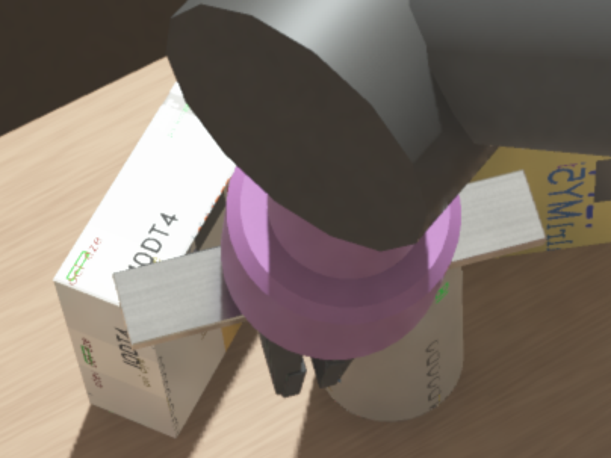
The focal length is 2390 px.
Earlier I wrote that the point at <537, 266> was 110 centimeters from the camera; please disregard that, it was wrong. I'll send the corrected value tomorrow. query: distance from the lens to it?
~88.8 centimeters

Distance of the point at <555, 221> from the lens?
~87.4 centimeters

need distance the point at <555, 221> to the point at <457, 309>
~7.5 centimeters

